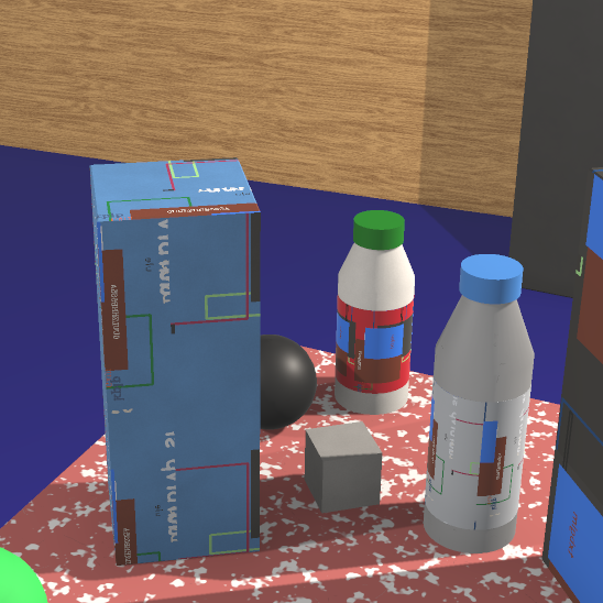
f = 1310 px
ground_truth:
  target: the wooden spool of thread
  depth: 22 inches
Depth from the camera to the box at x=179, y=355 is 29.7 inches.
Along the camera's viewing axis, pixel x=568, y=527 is 30.8 inches out.
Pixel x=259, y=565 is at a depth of 32.1 inches.
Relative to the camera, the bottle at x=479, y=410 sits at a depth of 30.9 inches.
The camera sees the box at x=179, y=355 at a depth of 29.7 inches.
